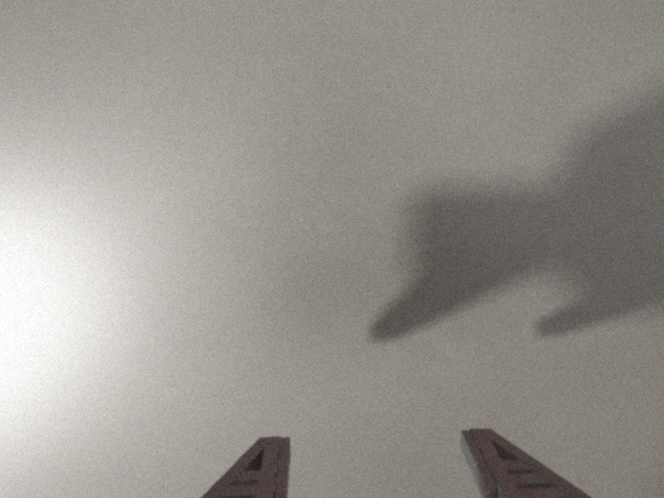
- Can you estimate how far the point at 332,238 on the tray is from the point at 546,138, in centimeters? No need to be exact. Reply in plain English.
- My estimate is 6 centimetres.
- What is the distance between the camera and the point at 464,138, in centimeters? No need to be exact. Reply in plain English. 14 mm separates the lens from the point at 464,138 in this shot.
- Roughly 14 centimetres. The 14 mm figure must have the wrong number or unit.
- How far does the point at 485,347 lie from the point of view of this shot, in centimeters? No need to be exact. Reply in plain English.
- Around 15 centimetres.
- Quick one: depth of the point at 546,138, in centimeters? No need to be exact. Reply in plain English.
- 14 centimetres or so.
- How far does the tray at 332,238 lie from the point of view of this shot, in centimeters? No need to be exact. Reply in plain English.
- Its depth is about 14 centimetres.
